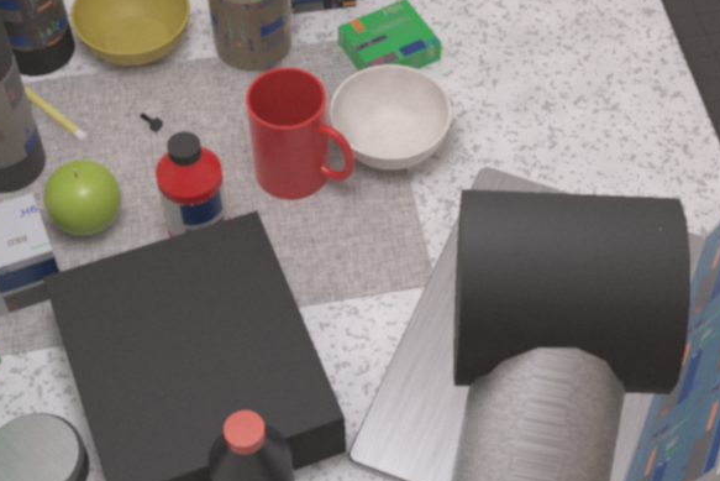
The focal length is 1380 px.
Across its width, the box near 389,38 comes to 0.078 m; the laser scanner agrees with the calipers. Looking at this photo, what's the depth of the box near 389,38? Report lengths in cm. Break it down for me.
Physical size = 7.8 cm (given)
Opposite edges: (350, 59), (428, 26)
Size in the image = √((428 - 350)² + (59 - 26)²) = 85 px
Distance from the camera = focal length × physical size / size in the image = 1380 × 7.8 / 85 = 126.6 cm
